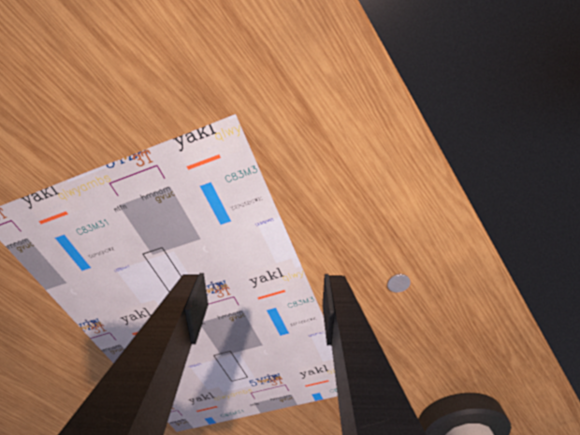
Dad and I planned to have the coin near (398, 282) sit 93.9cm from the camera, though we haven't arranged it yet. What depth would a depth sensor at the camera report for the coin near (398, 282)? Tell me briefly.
It's roughly 27cm from the lens.
